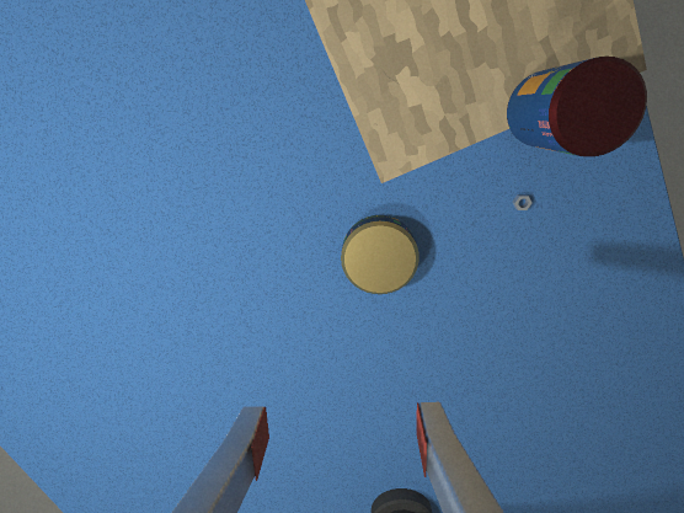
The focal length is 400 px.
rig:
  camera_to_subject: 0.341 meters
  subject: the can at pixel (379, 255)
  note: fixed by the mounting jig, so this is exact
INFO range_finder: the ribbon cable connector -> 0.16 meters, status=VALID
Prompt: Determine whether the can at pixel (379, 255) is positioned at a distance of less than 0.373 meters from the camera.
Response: Yes.

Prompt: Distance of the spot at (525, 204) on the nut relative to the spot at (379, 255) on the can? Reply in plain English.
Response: It comes to 0.135 meters.

